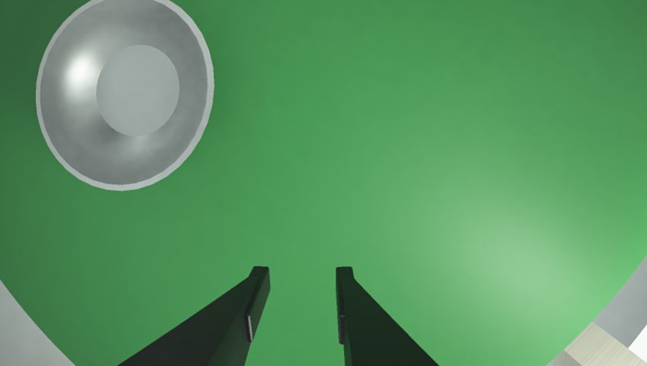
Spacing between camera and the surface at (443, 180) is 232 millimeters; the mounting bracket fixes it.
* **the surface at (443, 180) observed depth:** 232 millimeters
